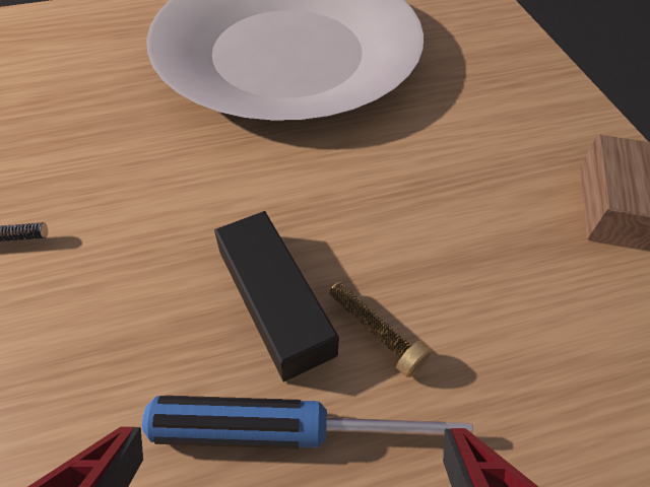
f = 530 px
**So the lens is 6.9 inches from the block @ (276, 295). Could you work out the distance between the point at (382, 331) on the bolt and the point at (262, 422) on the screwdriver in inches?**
1.9 inches

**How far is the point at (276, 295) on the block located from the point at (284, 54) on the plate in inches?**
6.1 inches

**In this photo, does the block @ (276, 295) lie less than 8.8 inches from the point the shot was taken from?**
Yes

